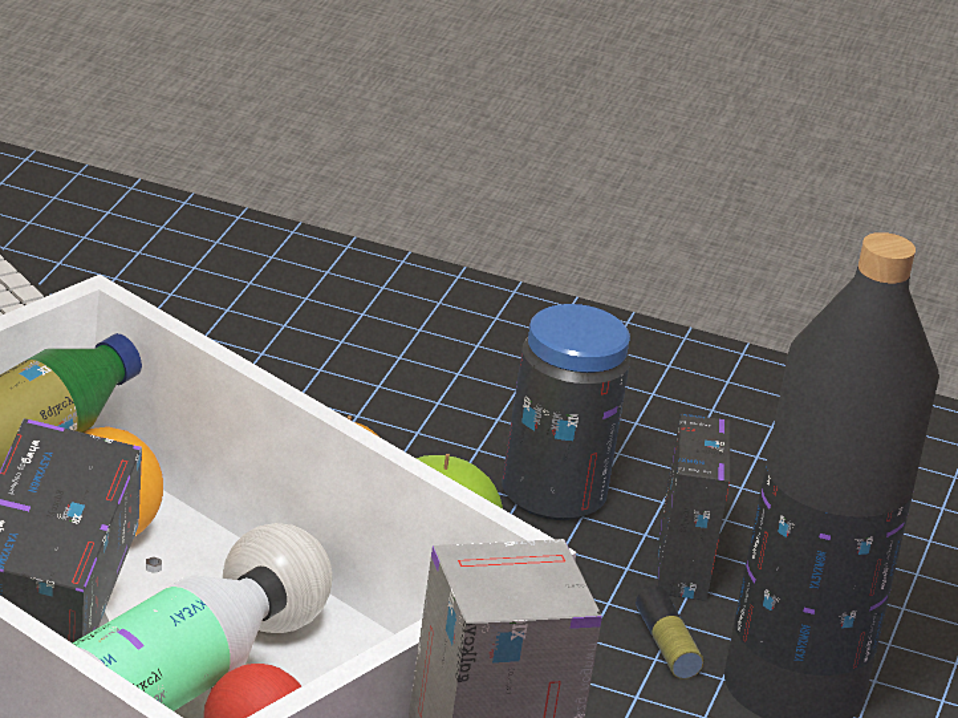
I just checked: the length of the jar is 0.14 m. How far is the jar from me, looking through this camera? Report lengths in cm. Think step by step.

Real size = 14.0 cm (from the question)
Edge pixels: (549, 517), (584, 305)
Size in the image = sqrt((584 - 549)**2 + (517 - 305)**2) = 215 px
Focal length ~ 3310 px
Distance = focal length * real size / size in the image = 3310 * 14.0 / 215 = 215.5 cm
